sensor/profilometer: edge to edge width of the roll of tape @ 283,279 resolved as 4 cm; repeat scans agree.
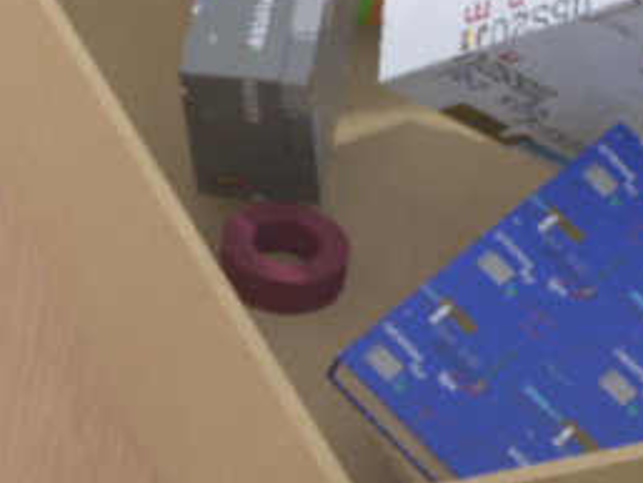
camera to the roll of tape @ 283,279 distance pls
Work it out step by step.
True span = 4.0 cm (given)
Edges: (220, 248), (346, 269)
Apparent span = √((346 - 220)² + (269 - 248)²) = 128 px
Focal length ≈ 2780 px
Depth = focal length × true span / apparent span = 2780 × 4.0 / 128 = 86.9 cm
